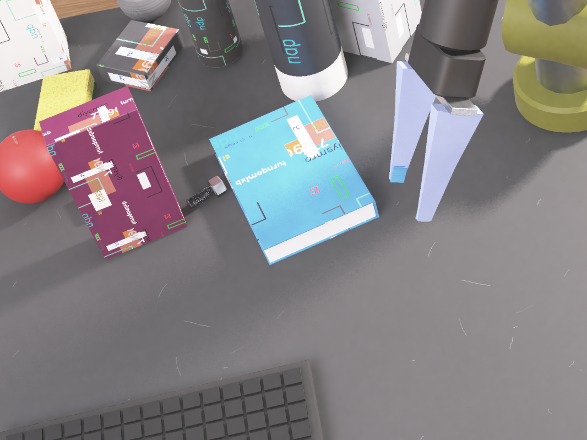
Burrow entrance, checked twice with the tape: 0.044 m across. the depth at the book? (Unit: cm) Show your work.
Physical span ≈ 12.0 cm
Endpoints: (240, 204), (345, 152)
Span in pixels = √((345 - 240)² + (204 - 152)²) = 117 px
Focal length ≈ 1300 px
Distance = focal length · physical span / span in pixels = 1300 · 12.0 / 117 = 133.3 cm
